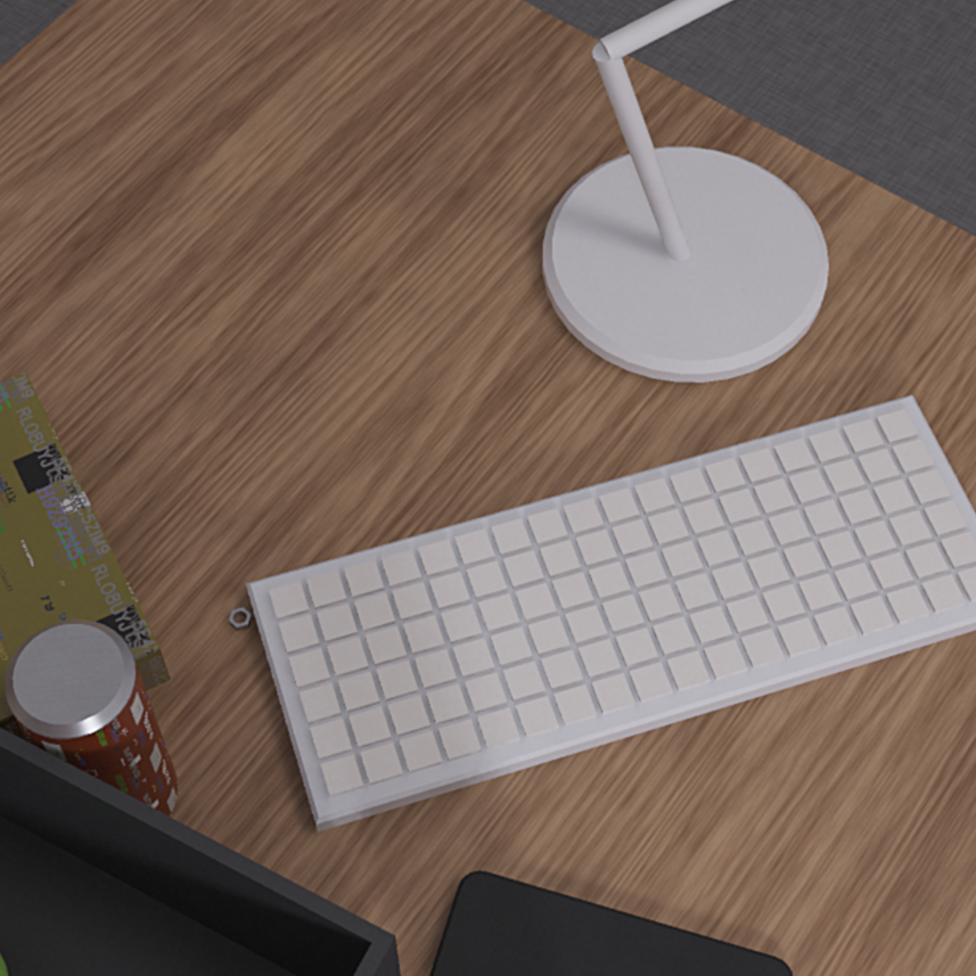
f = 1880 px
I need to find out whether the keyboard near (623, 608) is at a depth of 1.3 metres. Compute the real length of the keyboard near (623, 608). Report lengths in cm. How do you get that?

Distance ~ 91.7 cm
Edge pixels: (282, 707), (965, 498)
Apparent span = sqrt((965 - 282)**2 + (707 - 498)**2) = 714 px
True span = distance * apparent span / focal length = 91.7 * 714 / 1880 = 34.8 cm
